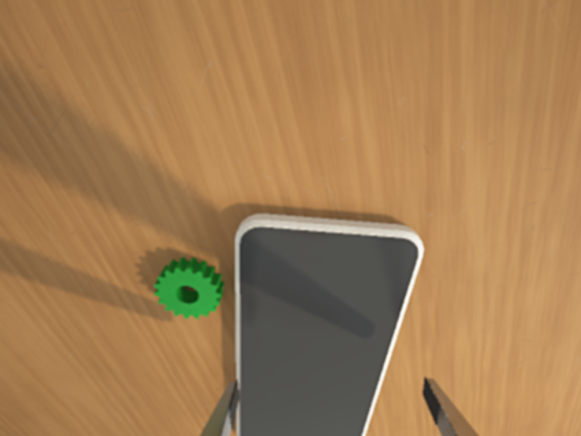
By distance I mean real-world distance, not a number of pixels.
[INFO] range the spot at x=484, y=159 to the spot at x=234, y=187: 92 millimetres
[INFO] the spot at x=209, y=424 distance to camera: 116 millimetres
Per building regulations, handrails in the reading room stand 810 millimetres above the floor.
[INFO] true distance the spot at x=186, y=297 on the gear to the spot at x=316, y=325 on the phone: 58 millimetres
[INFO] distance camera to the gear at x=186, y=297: 148 millimetres
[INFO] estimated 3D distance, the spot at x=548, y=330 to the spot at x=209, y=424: 160 millimetres
